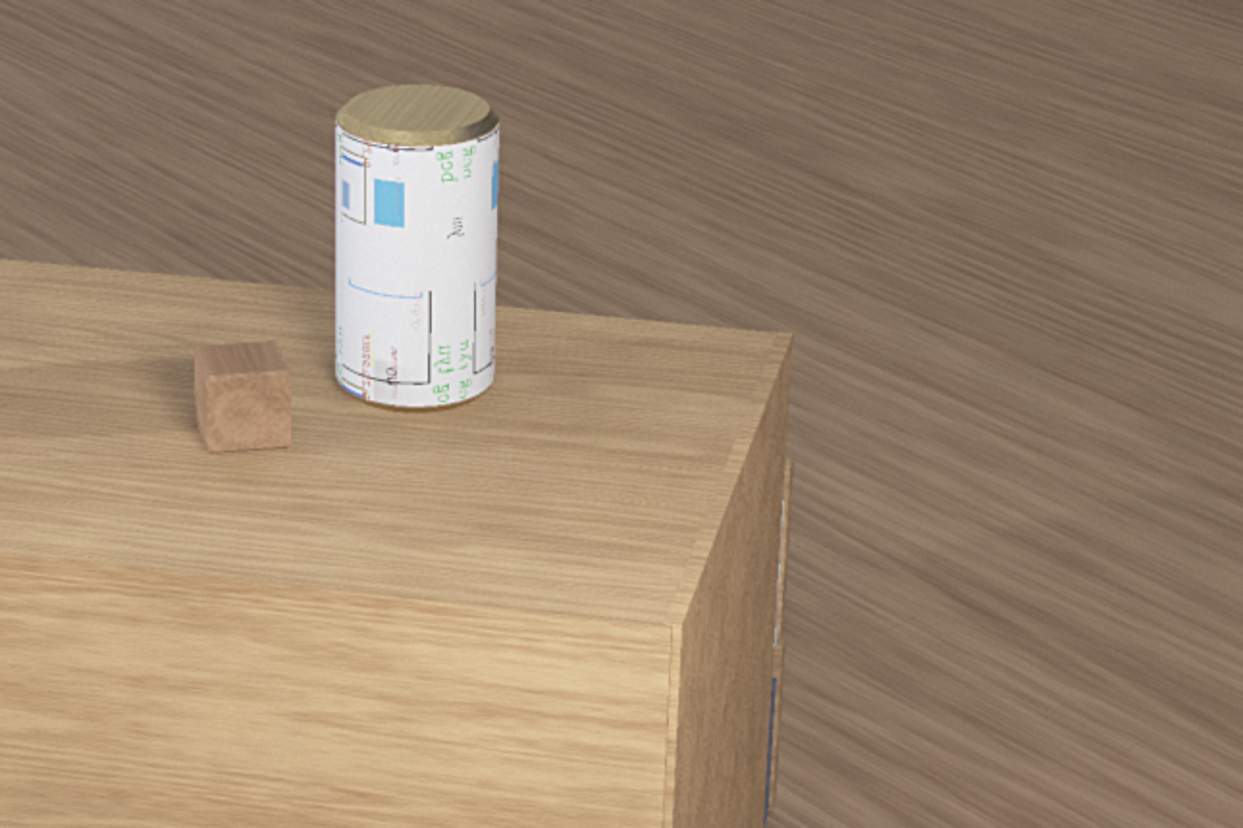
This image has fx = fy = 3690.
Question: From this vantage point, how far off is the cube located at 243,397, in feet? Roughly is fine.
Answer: 5 feet

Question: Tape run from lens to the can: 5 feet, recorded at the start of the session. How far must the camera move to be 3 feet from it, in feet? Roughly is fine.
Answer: 2 feet

